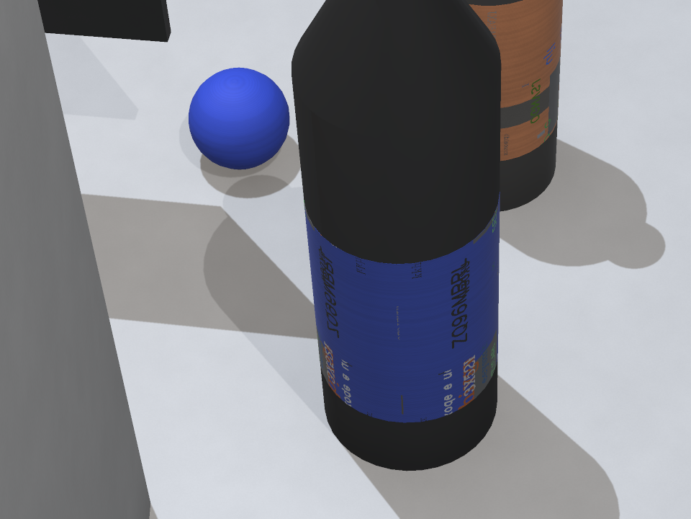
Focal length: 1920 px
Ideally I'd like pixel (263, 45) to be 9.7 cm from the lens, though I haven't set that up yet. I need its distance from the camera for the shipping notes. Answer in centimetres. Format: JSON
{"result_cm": 116.3}
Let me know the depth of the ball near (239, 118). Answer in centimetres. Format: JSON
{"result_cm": 105.3}
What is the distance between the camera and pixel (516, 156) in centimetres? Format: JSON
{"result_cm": 103.3}
